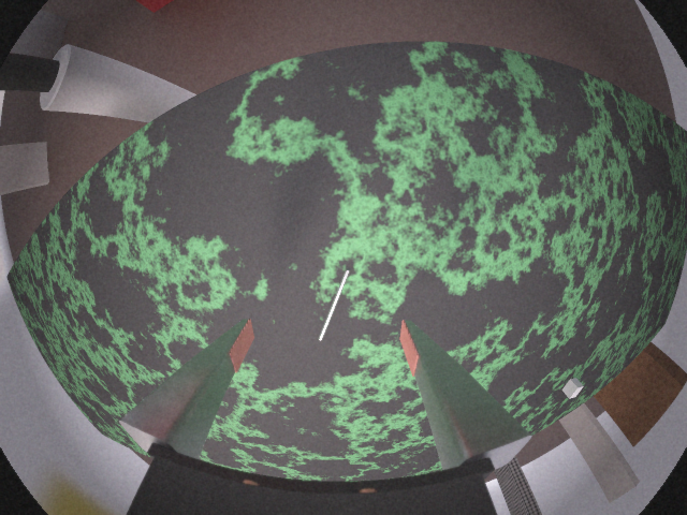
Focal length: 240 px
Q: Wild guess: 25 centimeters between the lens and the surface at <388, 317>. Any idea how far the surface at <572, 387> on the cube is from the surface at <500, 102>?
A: 41.7 centimeters.
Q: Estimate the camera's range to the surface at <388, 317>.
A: 18.4 centimeters.
